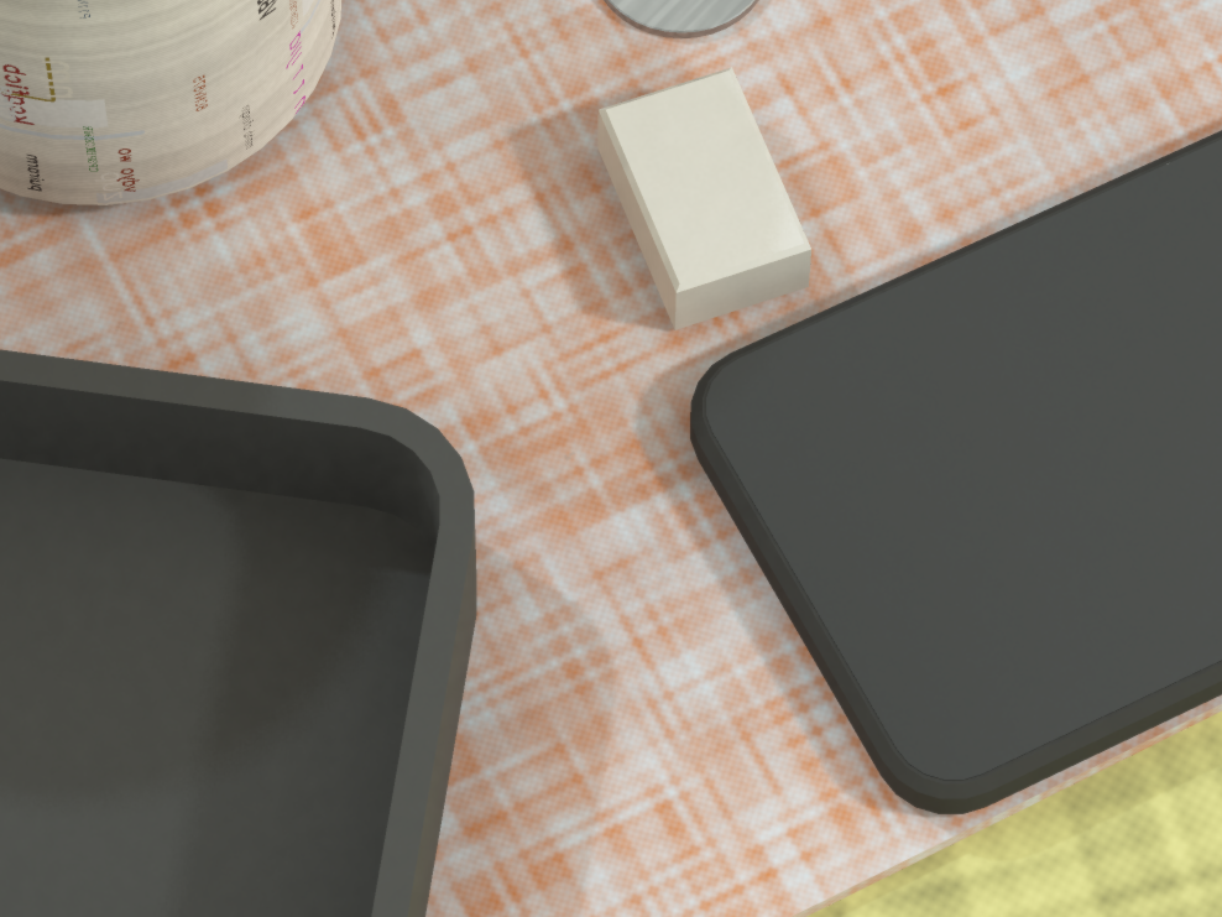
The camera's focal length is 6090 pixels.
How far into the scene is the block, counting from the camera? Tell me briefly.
Close to 82.3 centimeters.
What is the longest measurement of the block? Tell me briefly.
Probably 3.2 centimeters.
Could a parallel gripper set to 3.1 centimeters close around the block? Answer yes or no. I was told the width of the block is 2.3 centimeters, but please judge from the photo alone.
Yes
